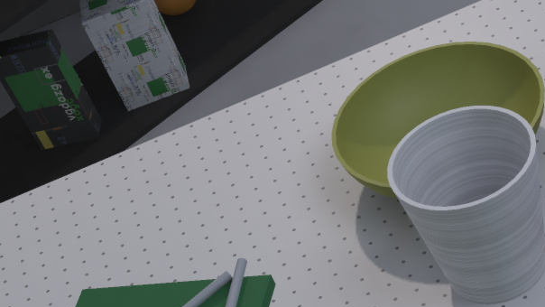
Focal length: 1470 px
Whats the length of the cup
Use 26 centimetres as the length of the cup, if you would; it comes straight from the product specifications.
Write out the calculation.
Real span = 26.0 cm (from the question)
Answer: 26.0 cm
